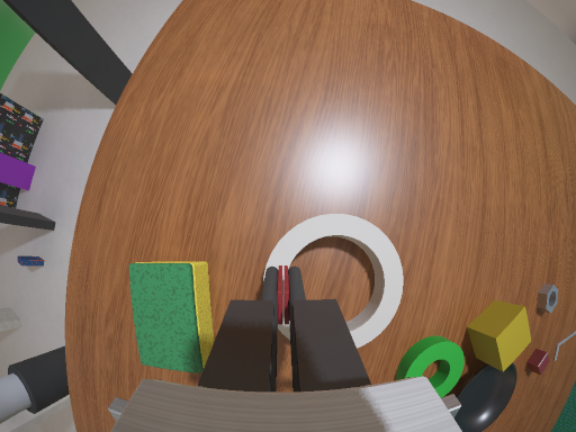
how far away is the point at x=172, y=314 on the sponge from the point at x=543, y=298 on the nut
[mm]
Approximately 398 millimeters.
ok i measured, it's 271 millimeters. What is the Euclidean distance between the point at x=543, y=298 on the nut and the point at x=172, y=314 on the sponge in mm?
271 millimeters.
